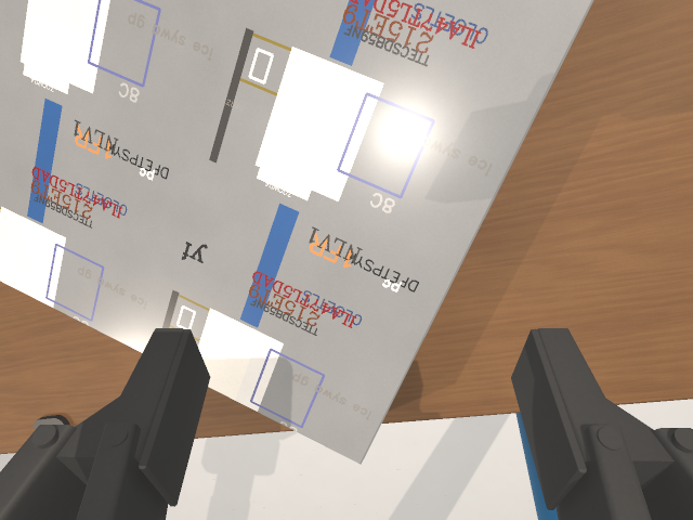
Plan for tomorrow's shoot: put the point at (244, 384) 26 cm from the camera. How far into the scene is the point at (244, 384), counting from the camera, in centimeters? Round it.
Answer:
20 cm
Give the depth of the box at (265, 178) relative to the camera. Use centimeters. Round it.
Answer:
18 cm
